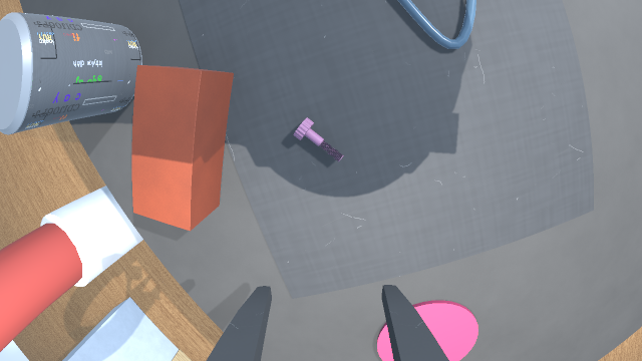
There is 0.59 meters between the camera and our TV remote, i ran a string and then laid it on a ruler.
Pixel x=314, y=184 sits 0.215 meters from the camera.
